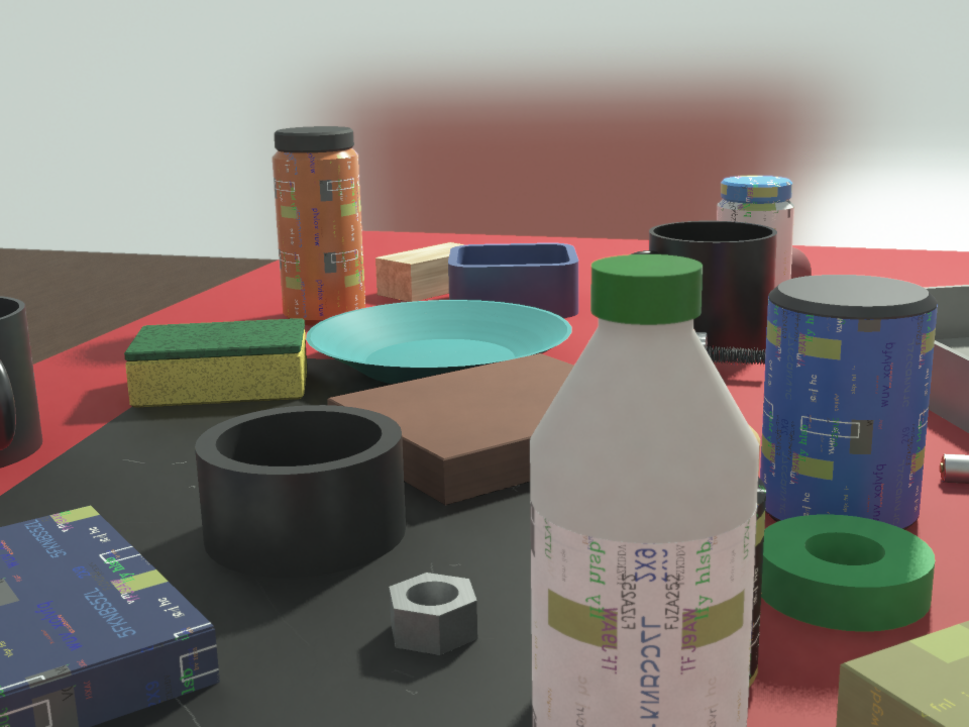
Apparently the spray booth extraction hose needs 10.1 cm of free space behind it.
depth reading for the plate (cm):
88.7
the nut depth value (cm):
45
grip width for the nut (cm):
3.3
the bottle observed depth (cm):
31
